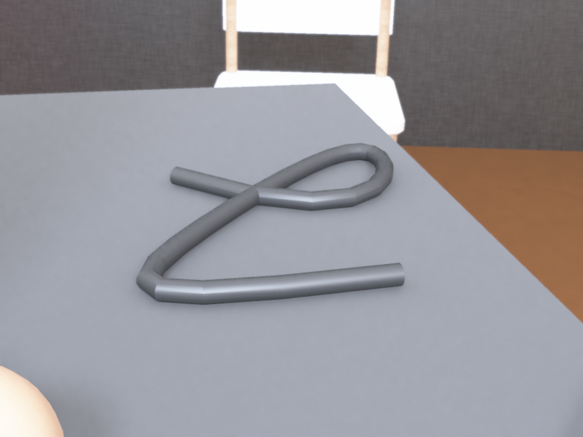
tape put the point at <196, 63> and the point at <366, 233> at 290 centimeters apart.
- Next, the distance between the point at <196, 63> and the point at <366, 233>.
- 290 centimeters
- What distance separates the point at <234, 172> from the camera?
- 32.7 centimeters
